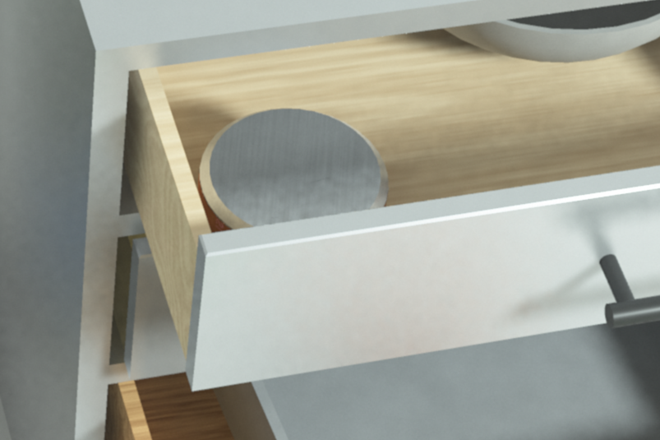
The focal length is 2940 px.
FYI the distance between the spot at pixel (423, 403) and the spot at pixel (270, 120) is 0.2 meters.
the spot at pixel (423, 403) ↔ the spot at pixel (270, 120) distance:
0.2 meters
